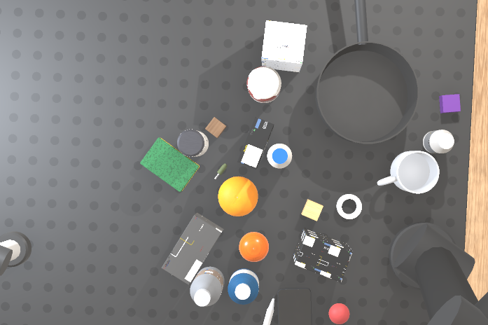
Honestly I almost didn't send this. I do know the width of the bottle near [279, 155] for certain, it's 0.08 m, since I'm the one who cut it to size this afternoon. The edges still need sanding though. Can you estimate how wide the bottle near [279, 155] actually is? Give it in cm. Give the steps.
Real size ≈ 8.0 cm, as given
So the width is 8.0 cm.
